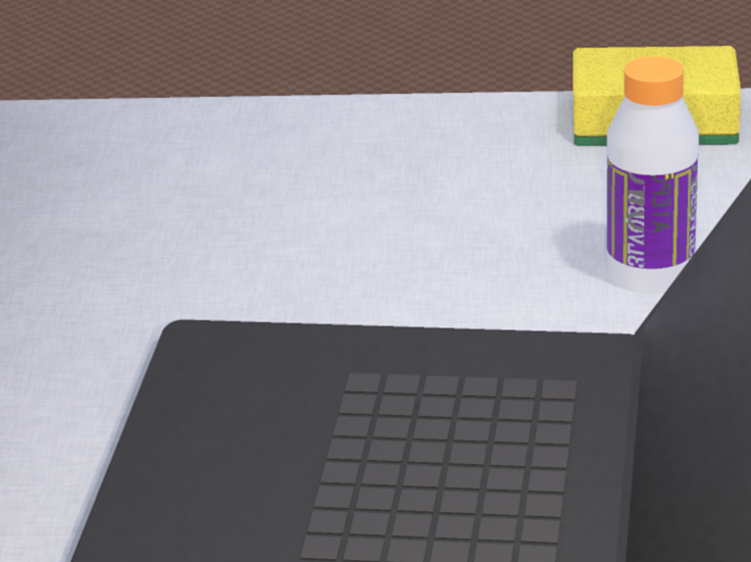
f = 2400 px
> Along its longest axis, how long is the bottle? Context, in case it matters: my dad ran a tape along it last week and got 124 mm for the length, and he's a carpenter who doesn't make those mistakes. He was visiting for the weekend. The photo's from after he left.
124 mm
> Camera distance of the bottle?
1213 mm
